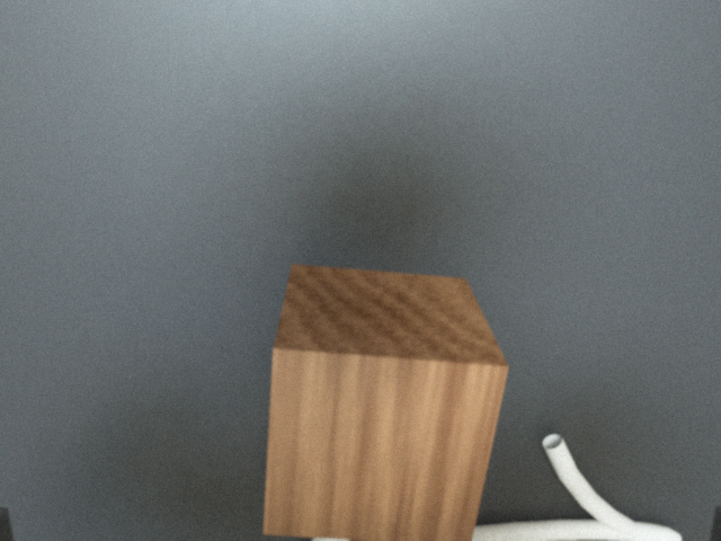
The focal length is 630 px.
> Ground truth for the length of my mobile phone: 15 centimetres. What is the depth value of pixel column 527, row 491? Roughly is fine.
Roughly 18 centimetres
